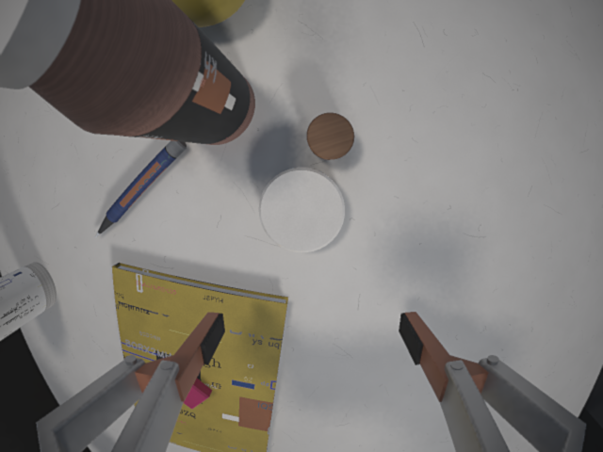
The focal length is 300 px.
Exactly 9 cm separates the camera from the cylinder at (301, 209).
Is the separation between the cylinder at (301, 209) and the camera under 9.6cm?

Yes

